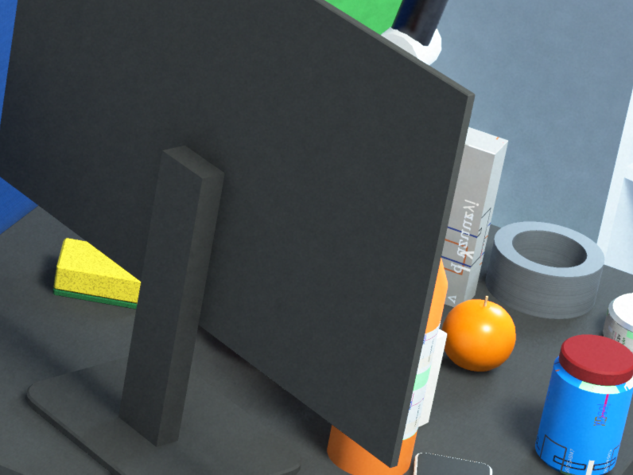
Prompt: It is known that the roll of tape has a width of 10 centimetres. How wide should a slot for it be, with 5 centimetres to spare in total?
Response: 15 centimetres

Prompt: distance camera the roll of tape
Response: 302 centimetres

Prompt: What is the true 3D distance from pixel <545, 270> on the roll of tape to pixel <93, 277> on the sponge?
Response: 41 centimetres

